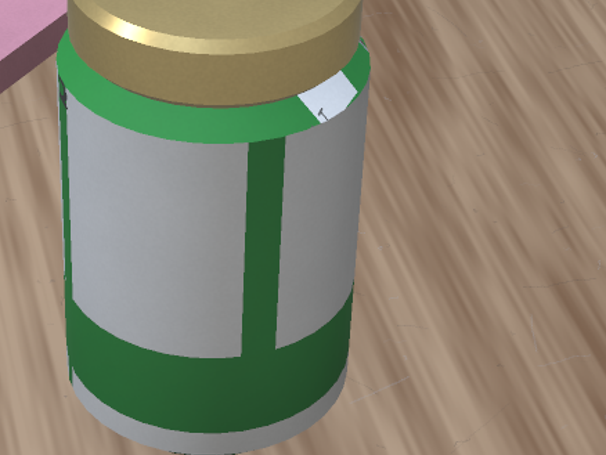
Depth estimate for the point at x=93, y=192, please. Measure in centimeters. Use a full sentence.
The camera is separated from the point at x=93, y=192 by 38.4 centimeters.
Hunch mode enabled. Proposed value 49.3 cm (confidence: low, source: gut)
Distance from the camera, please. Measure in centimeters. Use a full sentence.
The point at x=93, y=192 has a depth from the camera of 38.4 centimeters.
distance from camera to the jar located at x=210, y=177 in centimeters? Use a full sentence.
The camera sees the jar located at x=210, y=177 at a depth of 37 centimeters.
